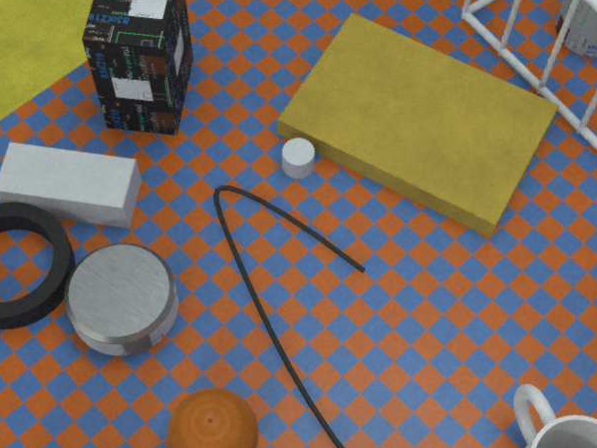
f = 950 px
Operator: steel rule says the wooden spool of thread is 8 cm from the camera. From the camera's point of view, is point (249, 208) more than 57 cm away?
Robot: yep
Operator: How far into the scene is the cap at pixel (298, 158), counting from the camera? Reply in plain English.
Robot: The distance from the camera to the cap at pixel (298, 158) is 81 cm.
